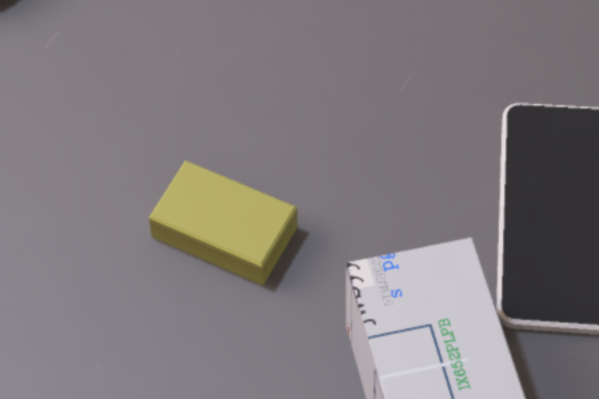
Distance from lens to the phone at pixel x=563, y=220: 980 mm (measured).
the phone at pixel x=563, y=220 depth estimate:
980 mm.
